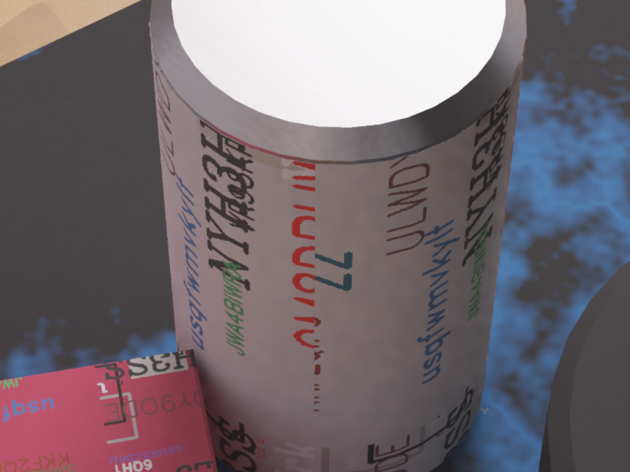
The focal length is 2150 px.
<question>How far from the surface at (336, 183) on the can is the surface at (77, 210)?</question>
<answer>roughly 14.9 centimeters</answer>
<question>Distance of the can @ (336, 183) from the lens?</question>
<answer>36.2 centimeters, roughly.</answer>
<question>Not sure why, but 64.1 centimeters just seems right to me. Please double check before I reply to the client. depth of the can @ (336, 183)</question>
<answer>Looks like 36.2 centimeters.</answer>
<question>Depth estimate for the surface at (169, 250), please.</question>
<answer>Around 42 centimeters.</answer>
